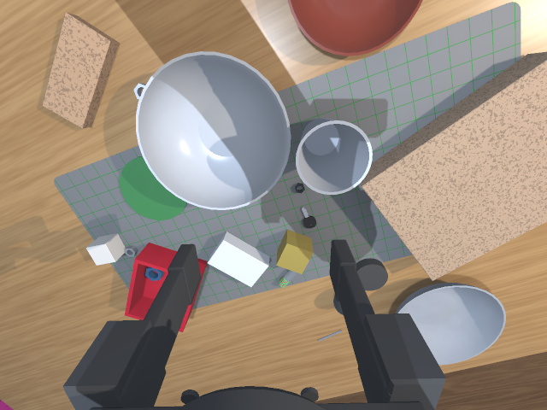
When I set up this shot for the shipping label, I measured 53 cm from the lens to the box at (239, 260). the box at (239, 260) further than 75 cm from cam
no
